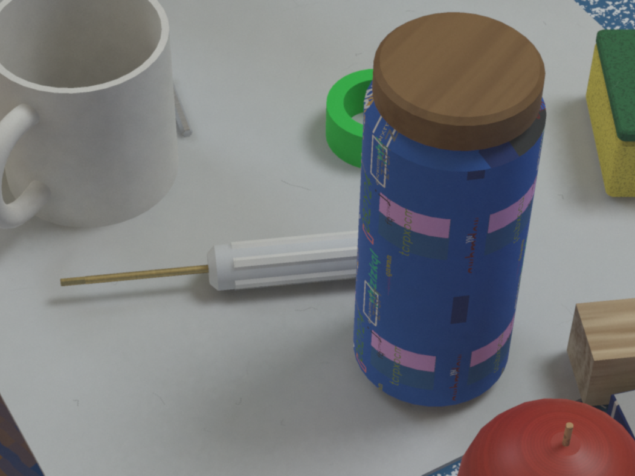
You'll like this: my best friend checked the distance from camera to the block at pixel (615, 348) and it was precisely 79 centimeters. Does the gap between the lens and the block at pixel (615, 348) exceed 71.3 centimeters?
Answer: yes
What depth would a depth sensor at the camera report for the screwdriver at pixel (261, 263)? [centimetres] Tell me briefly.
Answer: The depth is 84.6 centimeters.
